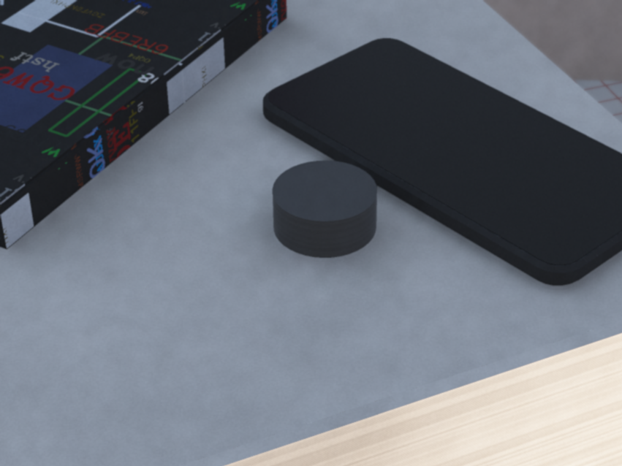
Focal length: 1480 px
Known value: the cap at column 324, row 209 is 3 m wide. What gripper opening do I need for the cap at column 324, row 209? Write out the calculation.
3 m can't be right, so I'll go by the picture.
Depth ≈ 48.6 cm
Opposite edges: (272, 209), (376, 209)
Apparent span = 376 - 272 = 104 px
Physical span = depth * apparent span / focal length = 48.6 * 104 / 1480 = 3.4 cm
